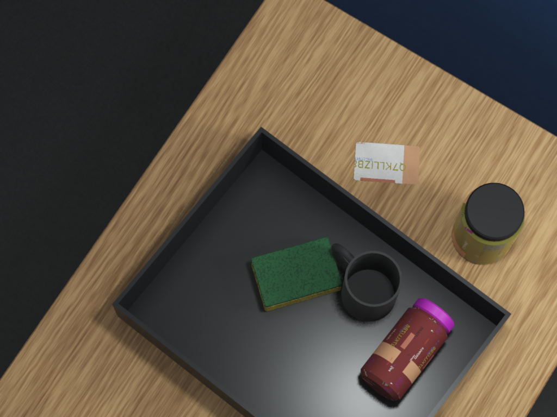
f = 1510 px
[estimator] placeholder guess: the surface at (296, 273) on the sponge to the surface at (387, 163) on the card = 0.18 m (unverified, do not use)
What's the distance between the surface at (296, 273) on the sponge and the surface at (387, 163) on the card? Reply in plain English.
The straight-line distance between the surface at (296, 273) on the sponge and the surface at (387, 163) on the card is 0.2 m.

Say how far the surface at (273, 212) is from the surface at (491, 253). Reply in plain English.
The surface at (273, 212) and the surface at (491, 253) are 0.29 m apart.

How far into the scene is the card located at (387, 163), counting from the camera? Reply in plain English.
The camera is separated from the card located at (387, 163) by 2.02 m.

